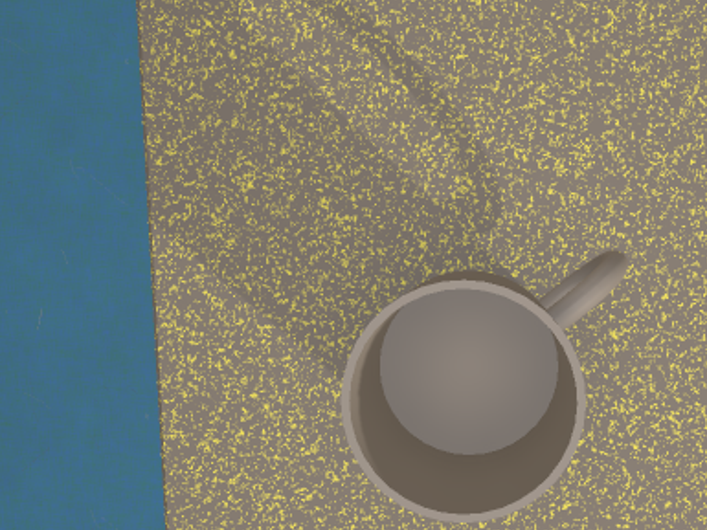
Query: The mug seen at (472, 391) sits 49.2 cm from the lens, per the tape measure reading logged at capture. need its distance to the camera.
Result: 49.2 cm
